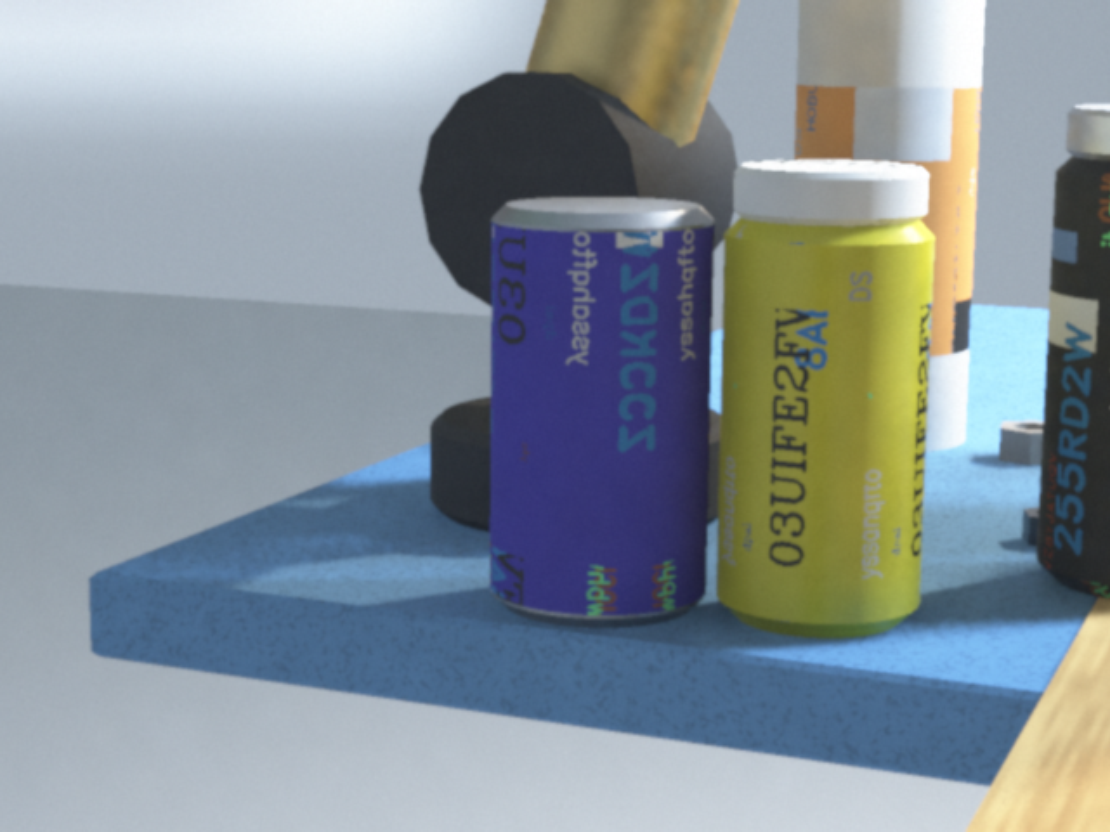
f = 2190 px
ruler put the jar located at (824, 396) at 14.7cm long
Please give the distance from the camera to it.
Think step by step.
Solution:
Real span = 14.7 cm (given)
Endpoints: (819, 637), (831, 162)
Apparent span = √((831 − 819)² + (637 − 162)²) = 475 px
Distance = focal length × real span / apparent span = 2190 × 14.7 / 475 = 67.8 cm
